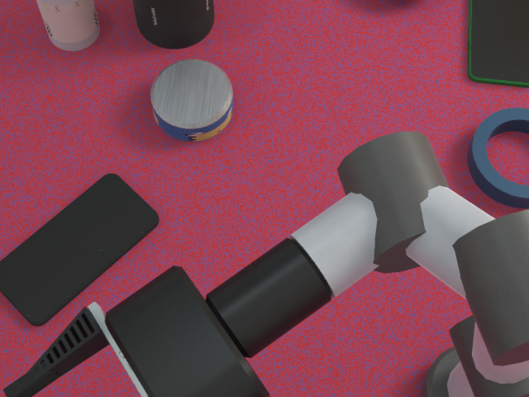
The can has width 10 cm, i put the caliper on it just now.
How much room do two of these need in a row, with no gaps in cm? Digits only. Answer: 20
